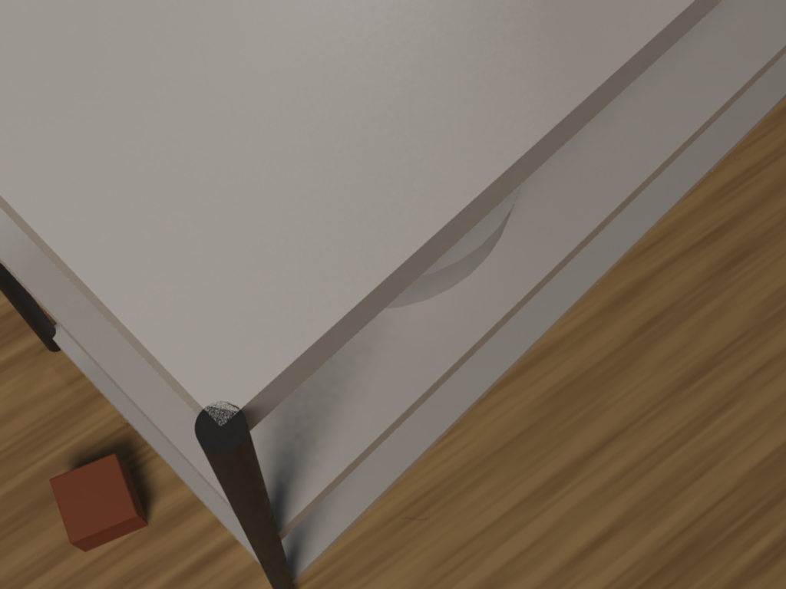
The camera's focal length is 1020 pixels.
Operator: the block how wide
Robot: For the block, the width is 32 mm.
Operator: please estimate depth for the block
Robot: The camera is separated from the block by 440 mm.
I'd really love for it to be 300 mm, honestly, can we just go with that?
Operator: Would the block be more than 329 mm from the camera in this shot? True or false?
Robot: True
